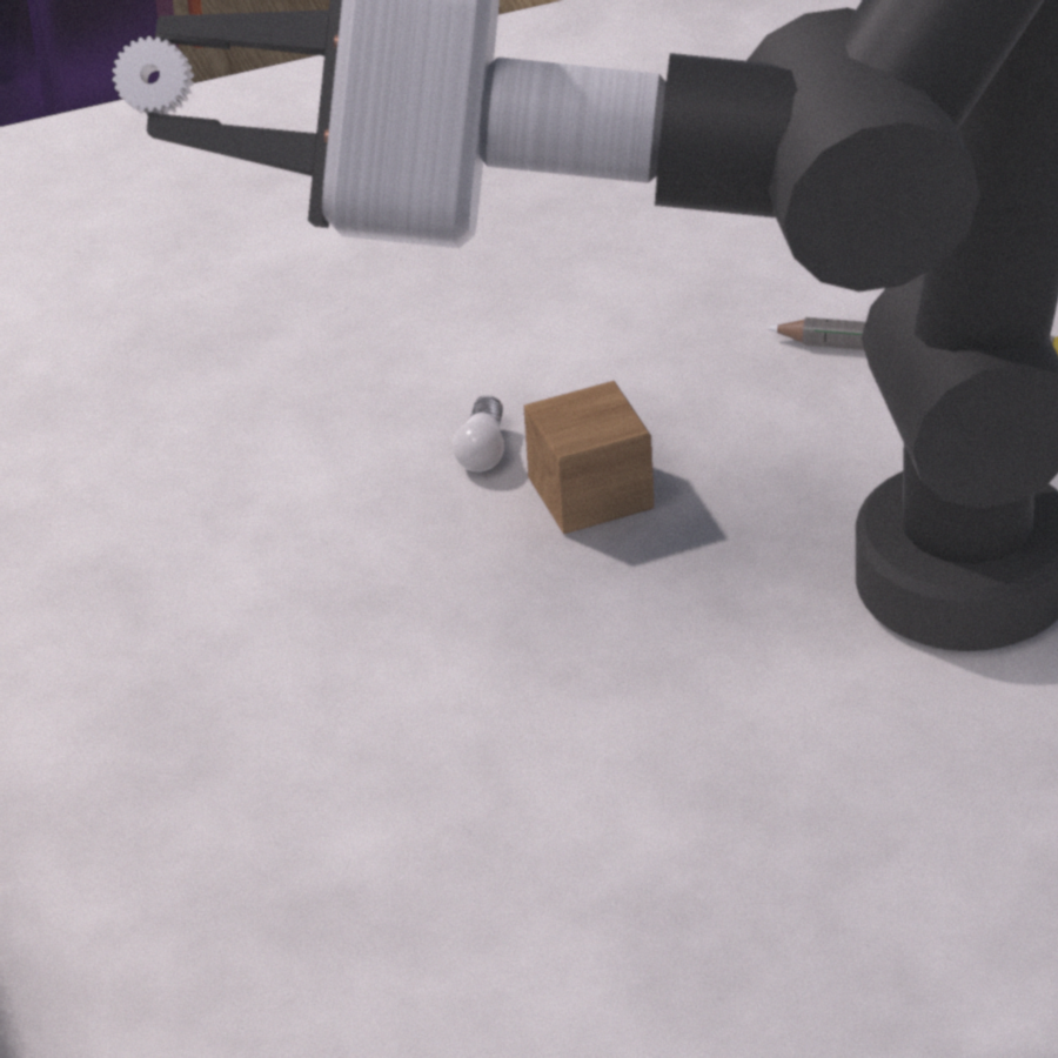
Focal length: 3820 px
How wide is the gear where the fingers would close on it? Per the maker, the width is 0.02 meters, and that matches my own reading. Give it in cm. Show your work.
True span = 2.0 cm (as stated)
There's nothing to calculate: the width is 2.0 cm.
